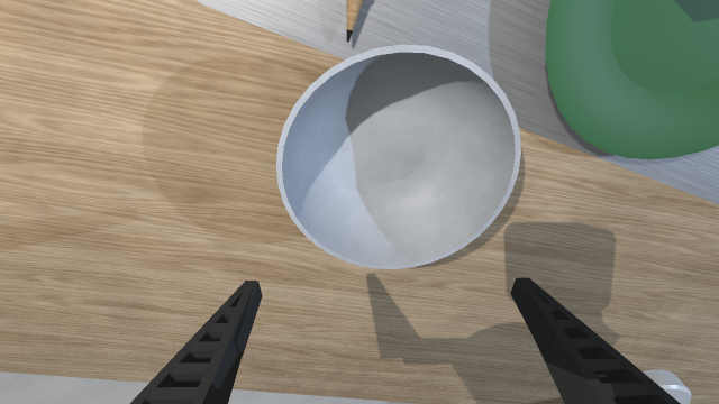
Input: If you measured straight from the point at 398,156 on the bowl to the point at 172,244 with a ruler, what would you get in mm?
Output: Around 192 millimetres, point to point.
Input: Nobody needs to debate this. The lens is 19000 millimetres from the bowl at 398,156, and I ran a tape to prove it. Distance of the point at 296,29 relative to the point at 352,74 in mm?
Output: Roughly 46 millimetres in a straight line.
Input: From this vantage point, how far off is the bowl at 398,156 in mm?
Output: About 215 millimetres, going by the photo. Is 19000 millimetres a typo?
